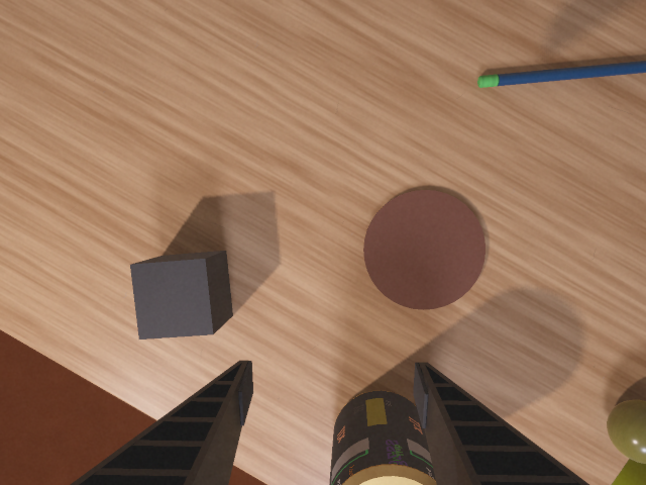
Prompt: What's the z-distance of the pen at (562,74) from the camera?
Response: 325 mm

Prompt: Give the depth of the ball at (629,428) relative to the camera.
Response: 318 mm

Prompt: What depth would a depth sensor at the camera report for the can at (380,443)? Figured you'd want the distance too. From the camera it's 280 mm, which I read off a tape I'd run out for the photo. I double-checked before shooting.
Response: 280 mm

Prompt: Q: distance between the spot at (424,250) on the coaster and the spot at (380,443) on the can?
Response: 140 mm

